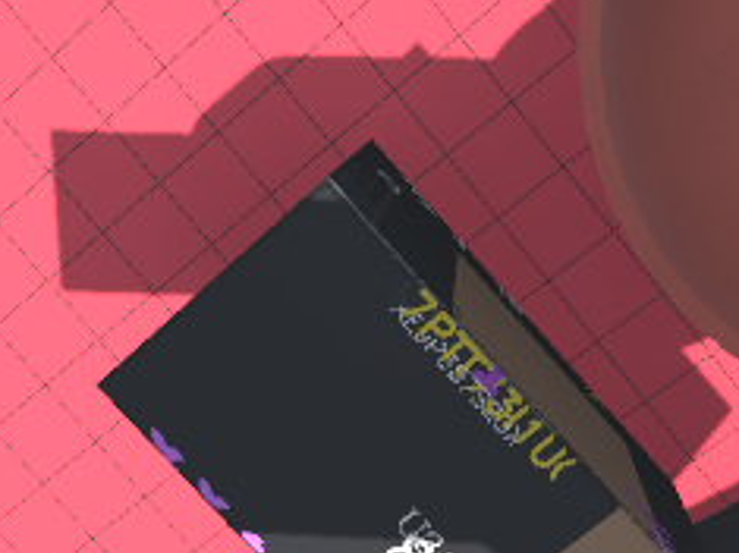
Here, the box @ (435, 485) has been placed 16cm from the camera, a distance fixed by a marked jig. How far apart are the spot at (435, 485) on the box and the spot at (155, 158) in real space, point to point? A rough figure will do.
10cm

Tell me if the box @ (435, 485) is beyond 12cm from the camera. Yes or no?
yes

